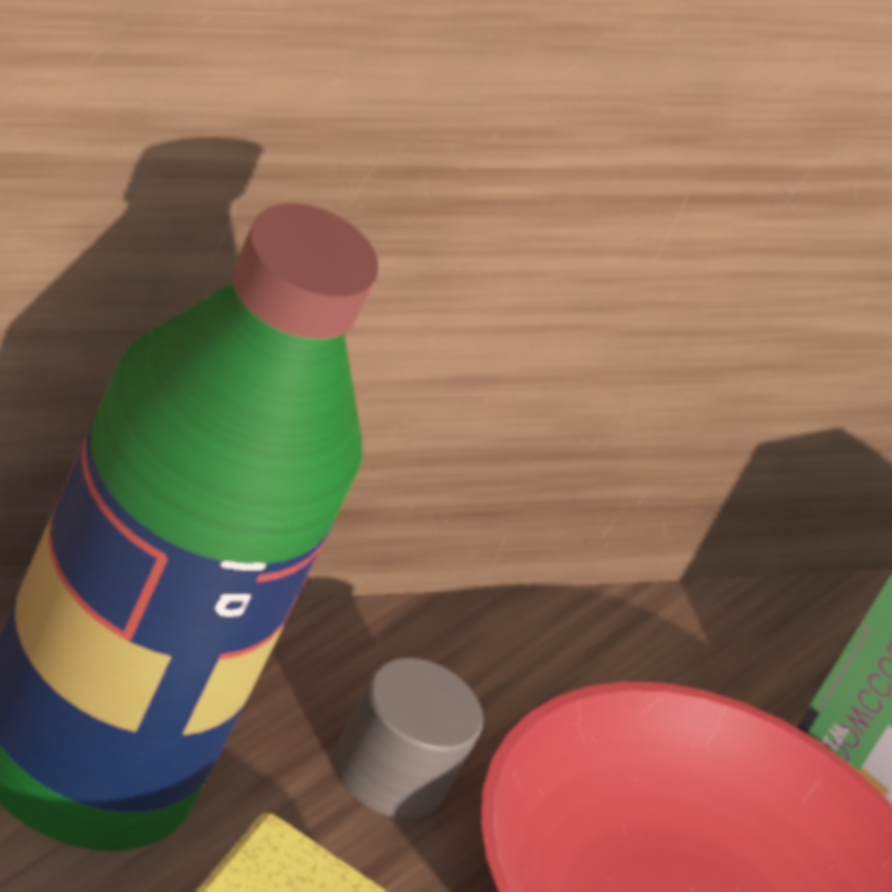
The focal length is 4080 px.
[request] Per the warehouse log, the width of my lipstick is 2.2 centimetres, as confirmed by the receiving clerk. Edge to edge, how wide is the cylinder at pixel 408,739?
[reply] Roughly 3 centimetres.
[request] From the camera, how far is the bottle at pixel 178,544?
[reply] Roughly 92.1 centimetres.
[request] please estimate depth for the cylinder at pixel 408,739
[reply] Approximately 100.8 centimetres.
